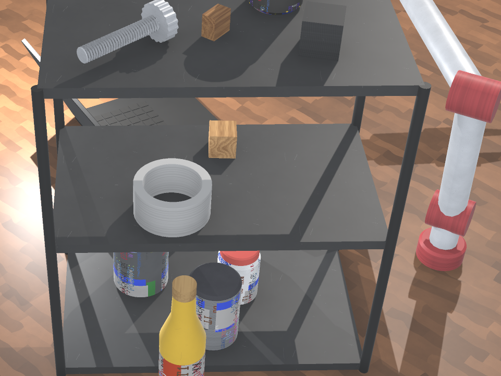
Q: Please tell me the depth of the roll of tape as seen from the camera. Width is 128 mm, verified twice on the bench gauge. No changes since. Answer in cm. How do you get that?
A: Actual span ≈ 12.8 cm (as stated)
Endpoints: (133, 197), (210, 197)
Span in pixels = 210 - 133 = 77 px
Focal length ≈ 1000 px
Distance from the camera = focal length × actual span / span in pixels = 1000 × 12.8 / 77 = 166.2 cm
